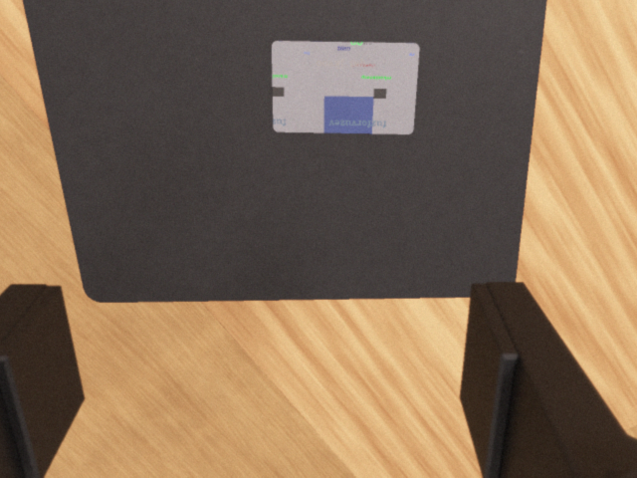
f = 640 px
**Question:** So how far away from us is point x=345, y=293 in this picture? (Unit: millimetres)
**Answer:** 440mm.

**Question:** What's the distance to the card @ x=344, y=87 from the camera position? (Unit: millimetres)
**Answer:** 381mm.

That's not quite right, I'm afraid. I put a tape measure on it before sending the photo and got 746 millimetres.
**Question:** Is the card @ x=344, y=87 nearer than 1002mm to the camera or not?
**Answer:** Yes.

